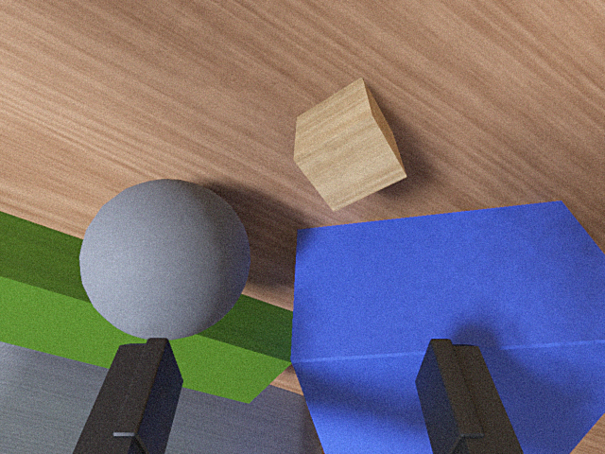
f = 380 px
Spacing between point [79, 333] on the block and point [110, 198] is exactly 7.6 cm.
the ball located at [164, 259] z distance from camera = 12.8 cm
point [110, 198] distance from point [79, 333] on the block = 7.6 cm
